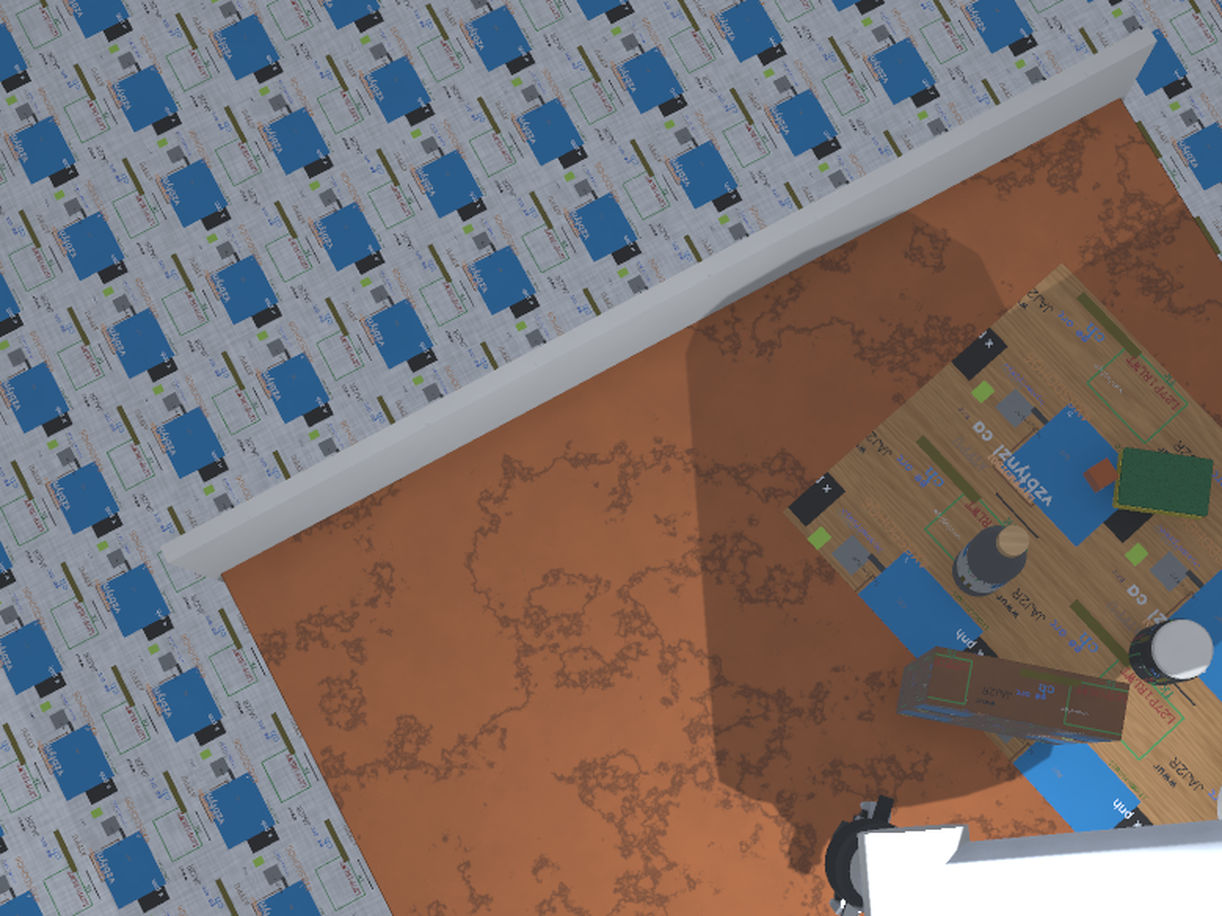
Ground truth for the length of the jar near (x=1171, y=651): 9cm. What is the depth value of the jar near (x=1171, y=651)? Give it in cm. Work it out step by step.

Physical span = 9.0 cm (your figure)
Endpoints: (1129, 660), (1211, 643)
Apparent span = √((1211 - 1129)² + (660 - 643)²) = 84 px
Focal length ≈ 1470 px
Depth = focal length × physical span / apparent span = 1470 × 9.0 / 84 = 157.5 cm
